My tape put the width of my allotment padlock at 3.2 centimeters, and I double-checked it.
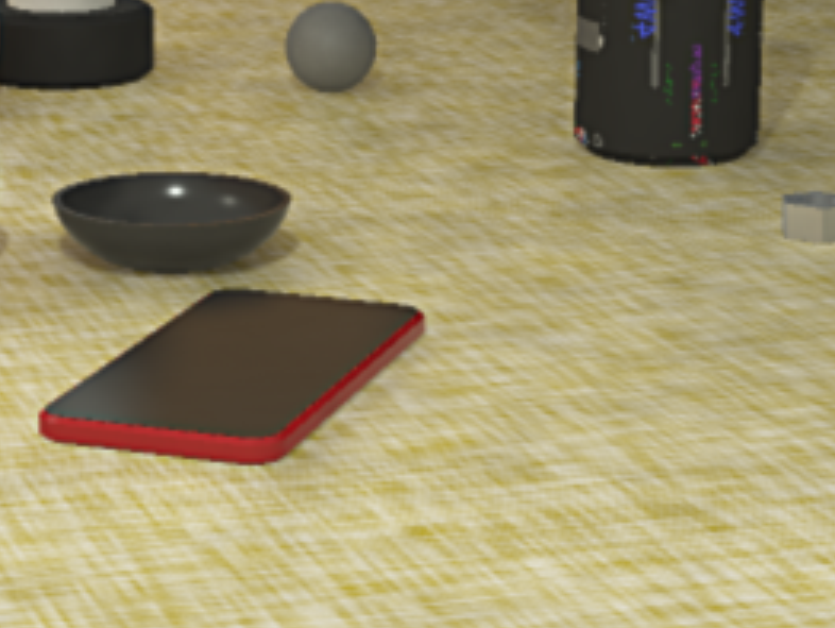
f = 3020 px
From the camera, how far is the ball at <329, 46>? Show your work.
True size: about 4.1 cm
Edges: (285, 46), (374, 46)
Size in the image = 374 - 285 = 89 px
Depth = focal length * true size / size in the image = 3020 * 4.1 / 89 = 139.1 cm
